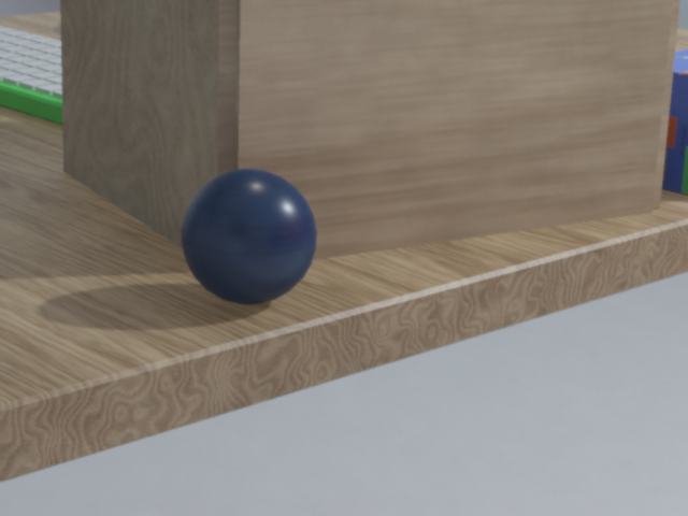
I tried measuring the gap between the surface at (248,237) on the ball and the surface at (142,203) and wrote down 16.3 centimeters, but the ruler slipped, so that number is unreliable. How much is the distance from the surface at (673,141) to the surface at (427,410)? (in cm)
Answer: about 155.2 cm
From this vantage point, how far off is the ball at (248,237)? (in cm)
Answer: about 62 cm
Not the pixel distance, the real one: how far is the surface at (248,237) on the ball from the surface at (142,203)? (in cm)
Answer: about 15.4 cm
